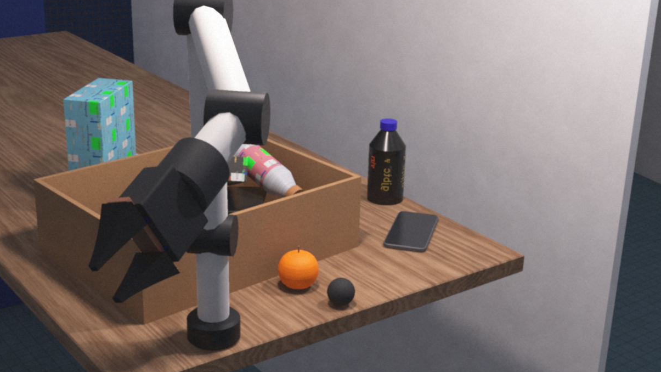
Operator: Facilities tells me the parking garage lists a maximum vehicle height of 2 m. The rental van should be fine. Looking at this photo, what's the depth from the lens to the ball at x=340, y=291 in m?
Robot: 1.39 m
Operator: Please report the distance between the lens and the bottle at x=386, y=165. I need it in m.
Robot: 1.74 m
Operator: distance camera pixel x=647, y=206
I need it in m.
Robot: 4.12 m
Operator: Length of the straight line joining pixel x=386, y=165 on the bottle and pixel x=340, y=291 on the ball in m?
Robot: 0.4 m
